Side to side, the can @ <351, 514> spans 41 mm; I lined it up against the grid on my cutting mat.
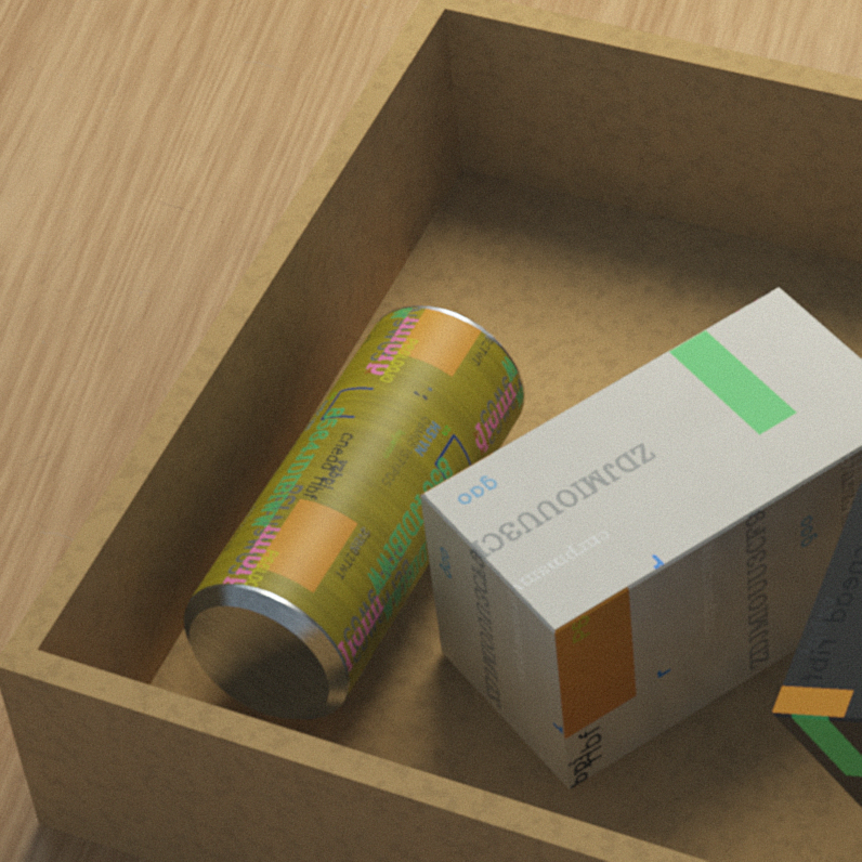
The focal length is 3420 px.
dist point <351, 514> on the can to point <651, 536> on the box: 73 mm.
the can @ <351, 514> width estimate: 41 mm.
